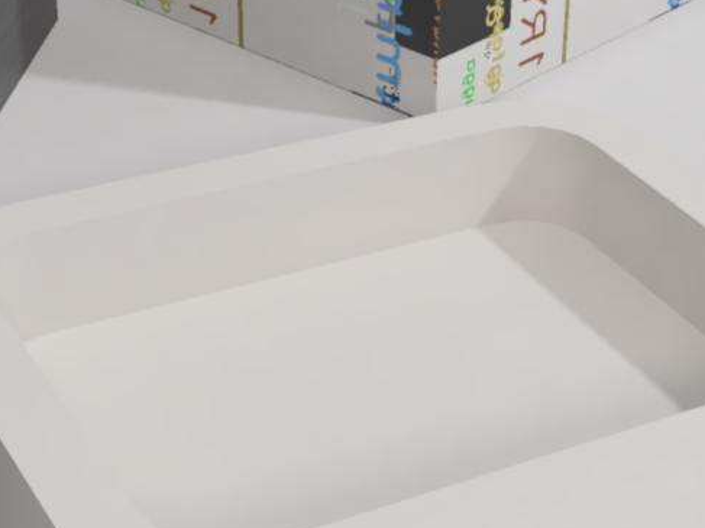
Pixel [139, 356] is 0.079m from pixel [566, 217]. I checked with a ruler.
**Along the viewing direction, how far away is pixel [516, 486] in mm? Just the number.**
239

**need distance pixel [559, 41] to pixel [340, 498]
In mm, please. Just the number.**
154

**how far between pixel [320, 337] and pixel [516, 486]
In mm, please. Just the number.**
69

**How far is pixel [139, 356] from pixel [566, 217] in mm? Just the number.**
79

